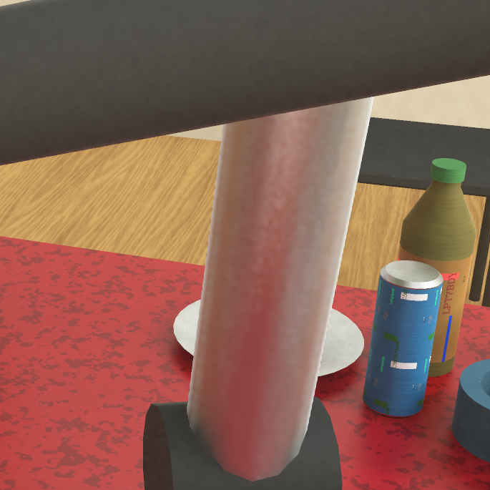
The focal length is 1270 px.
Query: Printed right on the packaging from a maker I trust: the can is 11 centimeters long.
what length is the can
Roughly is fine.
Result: 11 centimeters.
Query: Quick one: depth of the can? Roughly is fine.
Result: 85 centimeters.
